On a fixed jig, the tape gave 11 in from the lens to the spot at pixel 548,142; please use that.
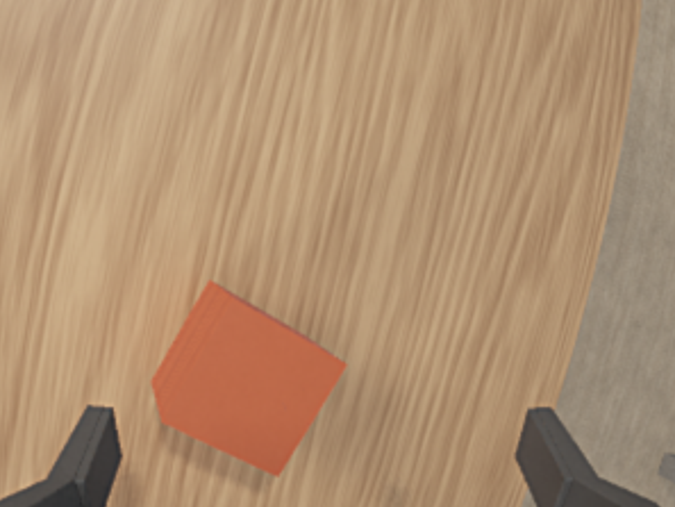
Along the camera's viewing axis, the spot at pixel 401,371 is 10.3 in out.
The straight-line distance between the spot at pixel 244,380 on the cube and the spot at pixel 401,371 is 3.7 in.
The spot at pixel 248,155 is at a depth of 9 in.
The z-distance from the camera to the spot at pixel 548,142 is 11 in.
